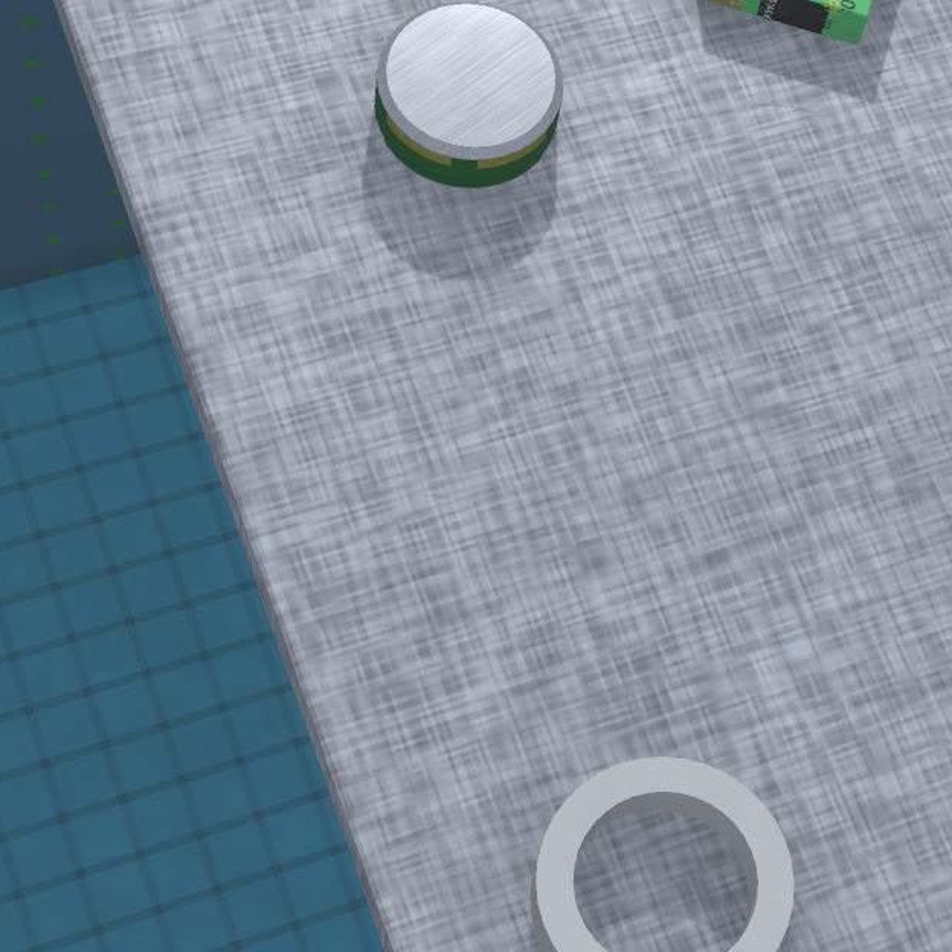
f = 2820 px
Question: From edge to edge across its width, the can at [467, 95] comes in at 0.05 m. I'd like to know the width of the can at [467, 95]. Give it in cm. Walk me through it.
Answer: Actual span = 5.0 cm (from the question)
There's nothing to calculate: the width is 5.0 cm.
